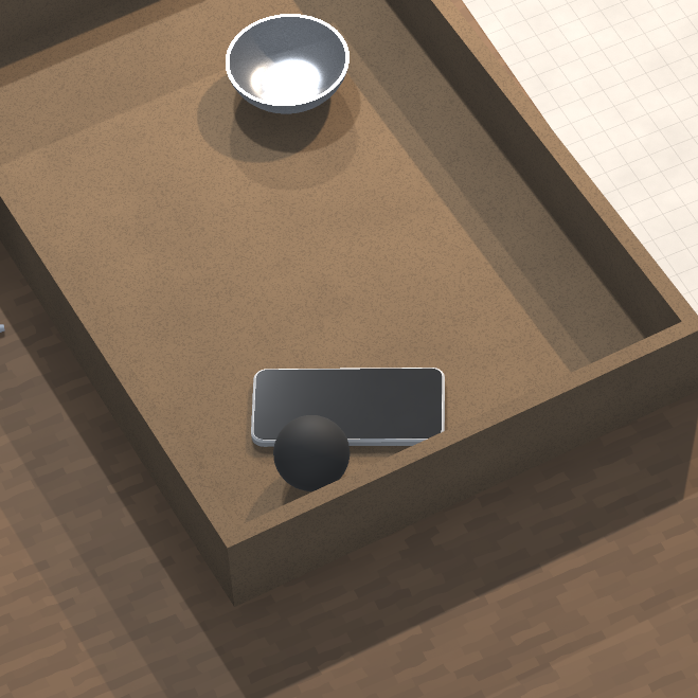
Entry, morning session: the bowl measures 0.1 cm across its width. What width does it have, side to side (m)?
It looks closer to 0.1 m, so I'd double-check that 0.1 cm.

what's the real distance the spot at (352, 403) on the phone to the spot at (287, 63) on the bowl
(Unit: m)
About 0.36 m.

